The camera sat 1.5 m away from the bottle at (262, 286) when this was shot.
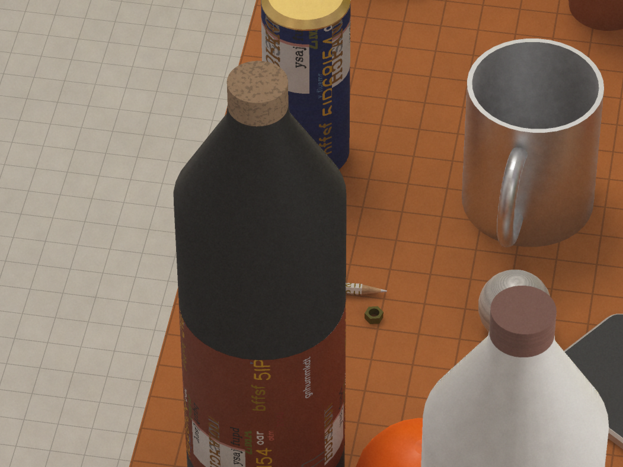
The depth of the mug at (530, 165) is 1.8 m.
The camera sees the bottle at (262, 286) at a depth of 1.5 m.
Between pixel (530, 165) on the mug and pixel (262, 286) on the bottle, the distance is 0.3 m.
